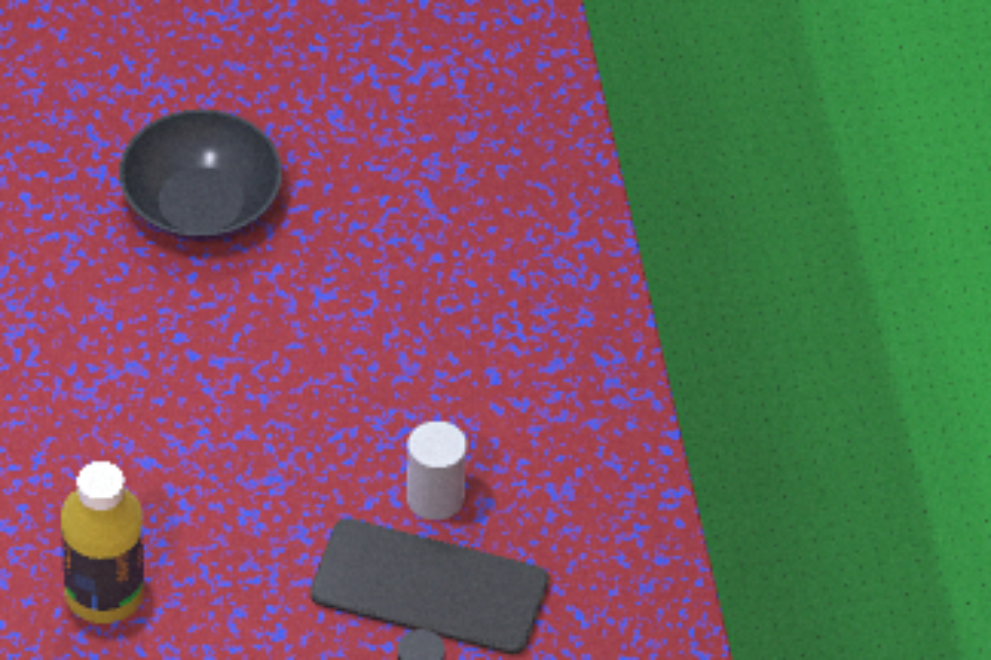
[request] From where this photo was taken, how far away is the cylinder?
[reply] ~4.3 meters
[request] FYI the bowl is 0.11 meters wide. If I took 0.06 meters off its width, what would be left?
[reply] 0.05 meters
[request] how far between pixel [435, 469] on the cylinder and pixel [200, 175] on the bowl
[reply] ~0.34 meters
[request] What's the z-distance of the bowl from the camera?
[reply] ~4.41 meters
